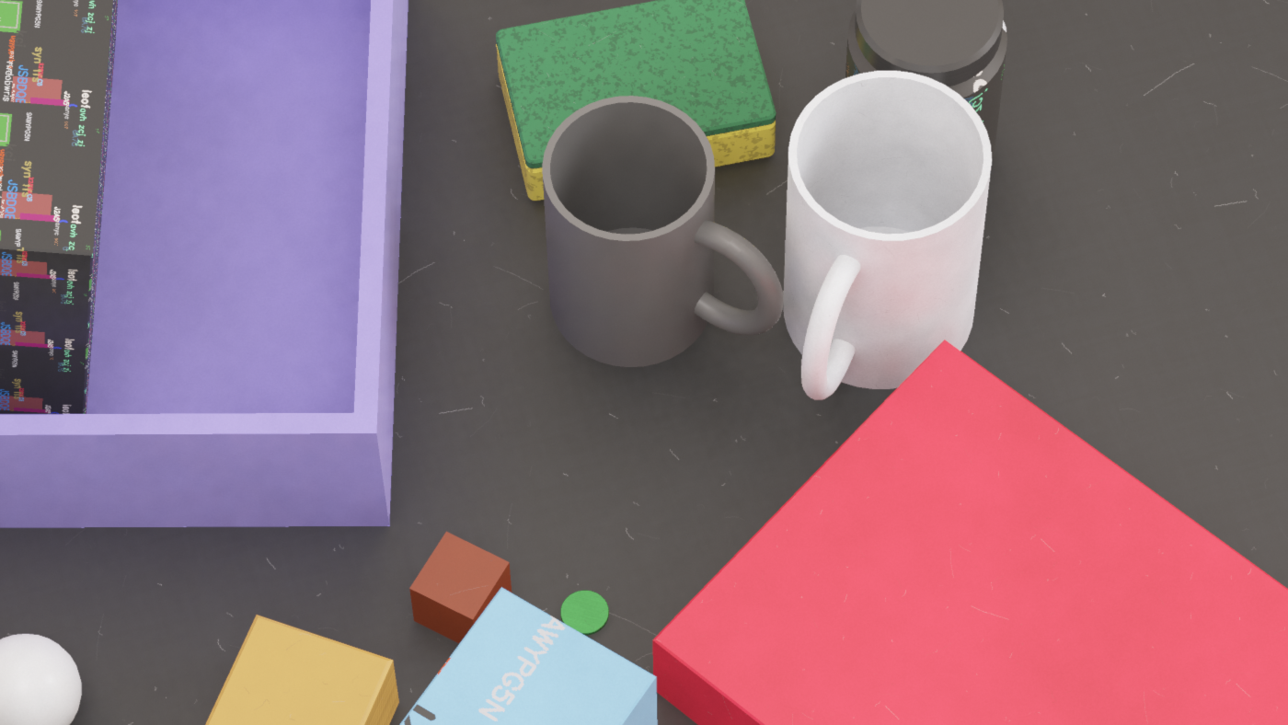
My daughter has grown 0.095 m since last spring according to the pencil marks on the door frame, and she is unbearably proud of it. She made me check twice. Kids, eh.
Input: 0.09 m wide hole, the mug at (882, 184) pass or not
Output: yes
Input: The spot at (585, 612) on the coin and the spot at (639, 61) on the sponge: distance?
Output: around 0.24 m
